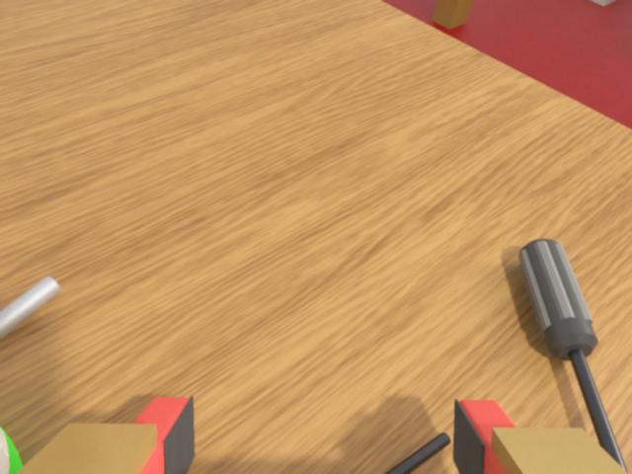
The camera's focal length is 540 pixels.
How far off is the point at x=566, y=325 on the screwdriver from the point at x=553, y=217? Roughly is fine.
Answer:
I'd say 0.09 m.
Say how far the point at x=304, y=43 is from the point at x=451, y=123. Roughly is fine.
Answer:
About 0.13 m.
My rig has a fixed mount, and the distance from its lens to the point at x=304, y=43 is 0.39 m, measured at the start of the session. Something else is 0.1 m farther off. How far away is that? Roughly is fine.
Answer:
It works out to 0.49 m.
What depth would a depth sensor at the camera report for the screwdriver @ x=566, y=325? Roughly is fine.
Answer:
Depth: 0.21 m.
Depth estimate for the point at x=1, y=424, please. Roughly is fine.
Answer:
0.19 m.
